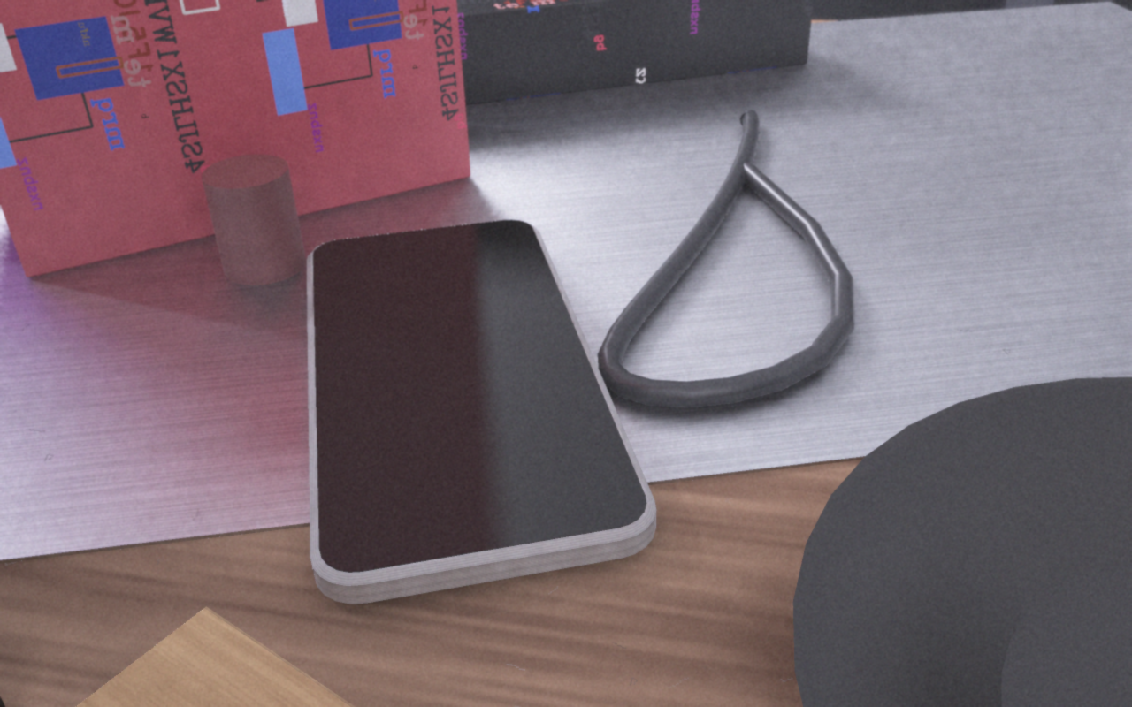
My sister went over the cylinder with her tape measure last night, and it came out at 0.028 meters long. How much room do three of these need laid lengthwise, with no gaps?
0.084 meters

